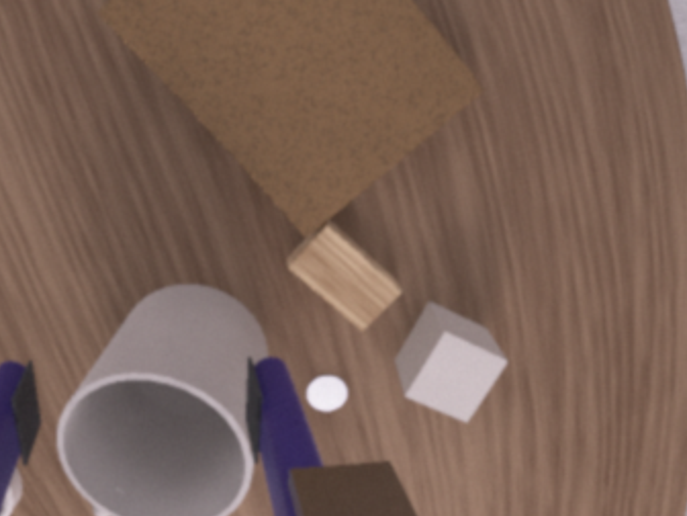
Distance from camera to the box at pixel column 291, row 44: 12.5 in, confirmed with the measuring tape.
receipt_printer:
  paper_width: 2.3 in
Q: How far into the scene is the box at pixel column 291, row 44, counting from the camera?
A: 12.5 in
